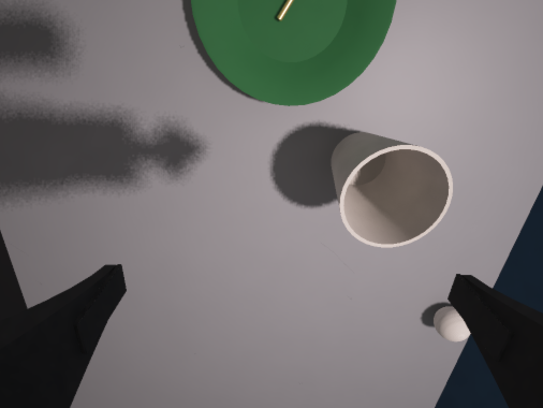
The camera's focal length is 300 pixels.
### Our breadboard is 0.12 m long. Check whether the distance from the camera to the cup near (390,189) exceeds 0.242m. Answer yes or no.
yes

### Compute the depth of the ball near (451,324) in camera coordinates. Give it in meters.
approximately 0.379m

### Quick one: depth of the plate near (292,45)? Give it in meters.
approximately 0.272m

